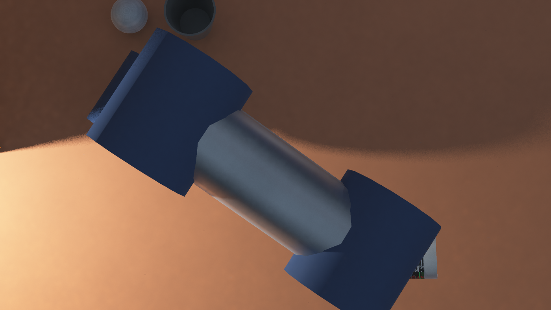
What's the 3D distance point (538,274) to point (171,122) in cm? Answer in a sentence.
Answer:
Measured in 3D, the distance from point (538,274) to point (171,122) is 81.3 cm.
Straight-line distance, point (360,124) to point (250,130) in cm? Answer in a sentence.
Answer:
Going straight from point (360,124) to point (250,130) covers 61 cm.
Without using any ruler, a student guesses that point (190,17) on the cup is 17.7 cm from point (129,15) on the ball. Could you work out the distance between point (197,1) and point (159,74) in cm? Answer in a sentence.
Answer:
Between point (197,1) and point (159,74), the distance is 62.3 cm.
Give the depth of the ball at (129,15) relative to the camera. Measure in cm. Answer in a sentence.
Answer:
The distance between the lens and the ball at (129,15) is 124.7 cm.
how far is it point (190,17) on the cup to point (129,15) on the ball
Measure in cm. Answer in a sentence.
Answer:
Measured in 3D, the distance from point (190,17) on the cup to point (129,15) on the ball is 10.2 cm.
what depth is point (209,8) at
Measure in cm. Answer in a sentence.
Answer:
Along the camera's viewing axis, point (209,8) is 126.6 cm out.
